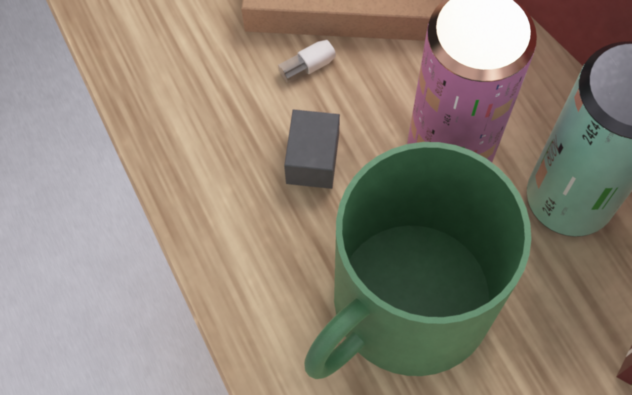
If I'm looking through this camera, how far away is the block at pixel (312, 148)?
roughly 54.3 centimetres
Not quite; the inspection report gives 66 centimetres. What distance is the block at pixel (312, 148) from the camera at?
66 centimetres
